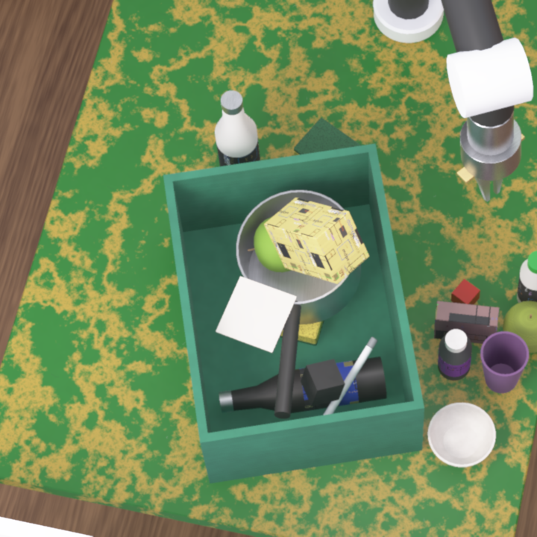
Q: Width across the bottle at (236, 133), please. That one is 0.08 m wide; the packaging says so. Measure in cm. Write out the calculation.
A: True size ≈ 8.0 cm (your figure)
No estimate is needed, so the answer is 8.0 cm.
